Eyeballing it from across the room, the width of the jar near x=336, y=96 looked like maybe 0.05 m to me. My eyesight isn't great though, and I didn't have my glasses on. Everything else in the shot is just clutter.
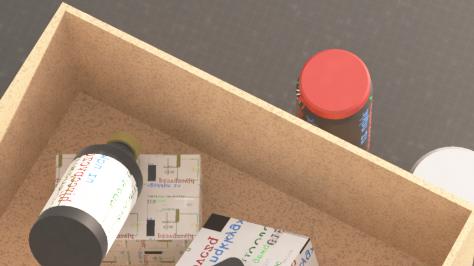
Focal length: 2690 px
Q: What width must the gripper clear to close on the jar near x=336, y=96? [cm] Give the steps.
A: Depth ≈ 229.9 cm
Opposite edges: (296, 97), (372, 102)
Apparent size = √((372 − 296)² + (102 − 97)²) = 76 px
Real size = depth × apparent size ÷ focal length = 229.9 × 76 ÷ 2690 = 6.5 cm
